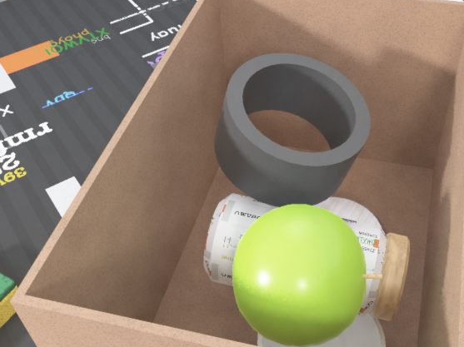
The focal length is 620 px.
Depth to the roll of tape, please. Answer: 444 mm
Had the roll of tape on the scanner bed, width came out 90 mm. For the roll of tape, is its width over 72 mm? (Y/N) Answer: Y
